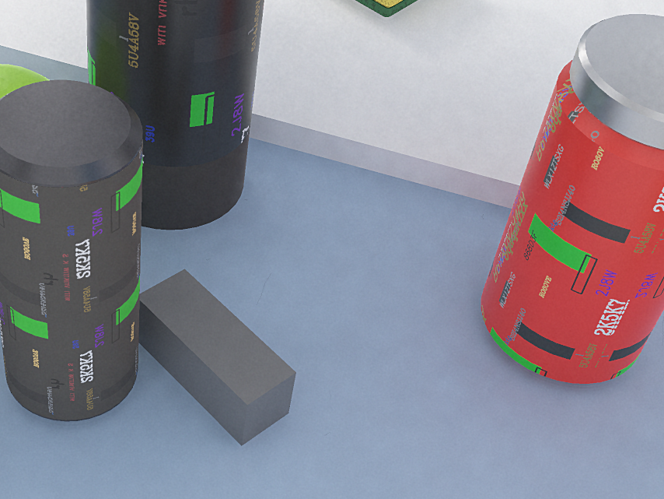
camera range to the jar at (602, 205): 40.7 cm.
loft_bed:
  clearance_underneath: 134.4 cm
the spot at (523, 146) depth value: 57.2 cm.
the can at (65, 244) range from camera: 35.8 cm.
